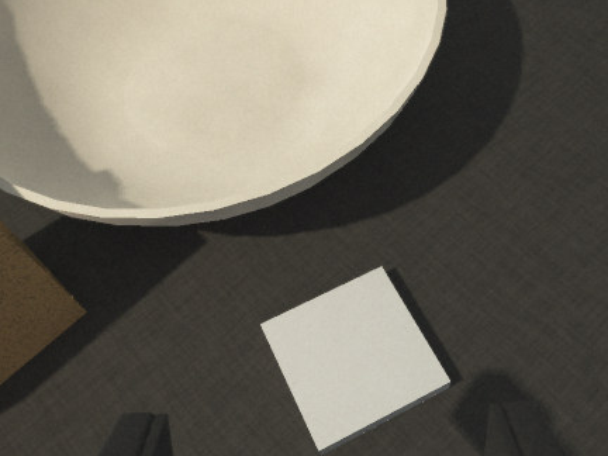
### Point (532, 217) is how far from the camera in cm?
22.9

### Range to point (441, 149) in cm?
24.9

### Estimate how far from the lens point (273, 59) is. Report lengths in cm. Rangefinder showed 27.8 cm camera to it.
27.8

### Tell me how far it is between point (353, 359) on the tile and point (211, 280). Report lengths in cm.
6

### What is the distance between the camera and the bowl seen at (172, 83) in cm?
27.7

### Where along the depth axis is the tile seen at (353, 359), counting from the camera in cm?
20.4

